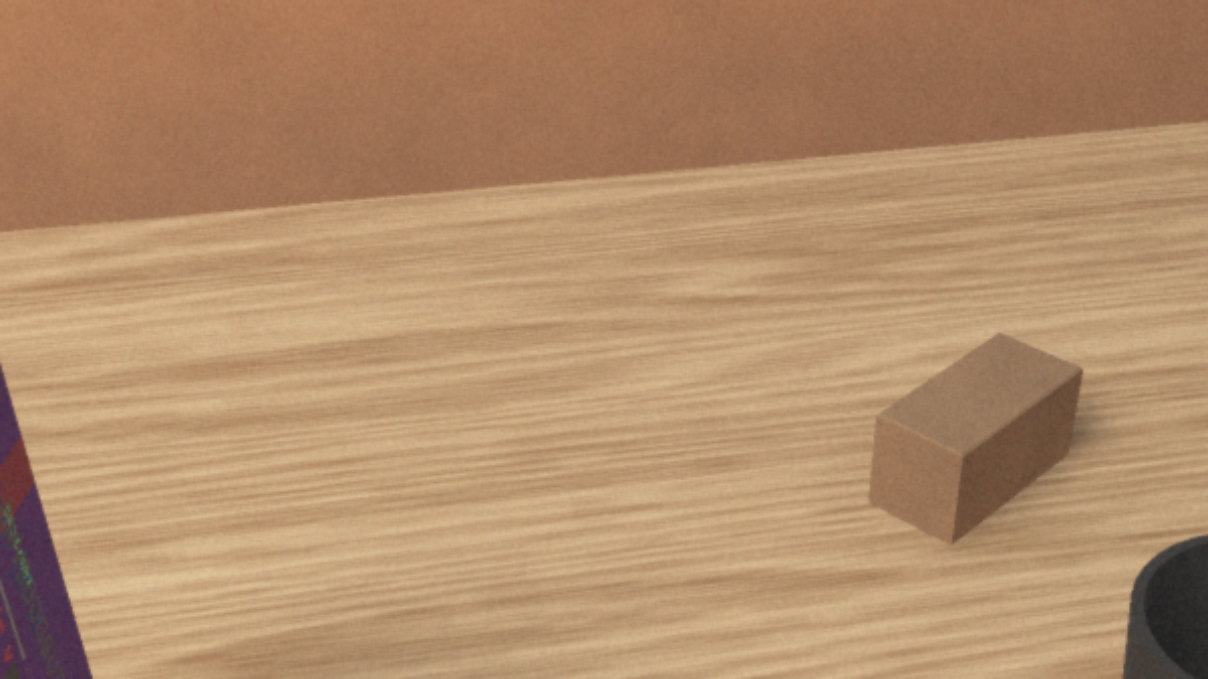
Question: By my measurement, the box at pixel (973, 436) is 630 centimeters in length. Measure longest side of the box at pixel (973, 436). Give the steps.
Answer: 630 centimeters can't be right, so I'll go by the picture.
Depth ~ 60.5 cm
Endpoints: (879, 507), (1065, 362)
Size in pixels = sqrt((1065 - 879)**2 + (507 - 362)**2) = 236 px
Focal length ~ 1690 px
Physical size = depth * size in pixels / focal length = 60.5 * 236 / 1690 = 8.4 cm
